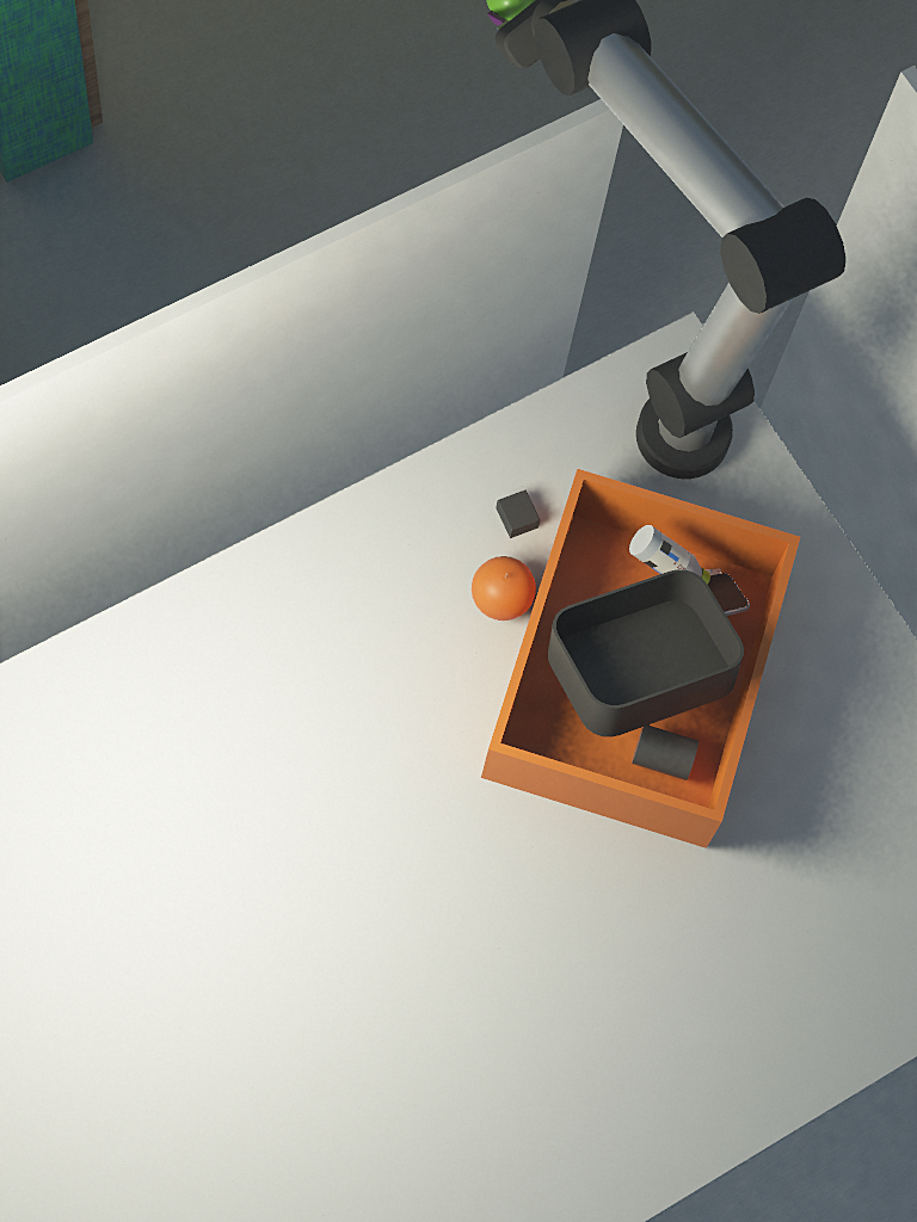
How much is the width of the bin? 0.23 m
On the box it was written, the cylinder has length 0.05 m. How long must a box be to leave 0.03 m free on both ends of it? 0.11 m
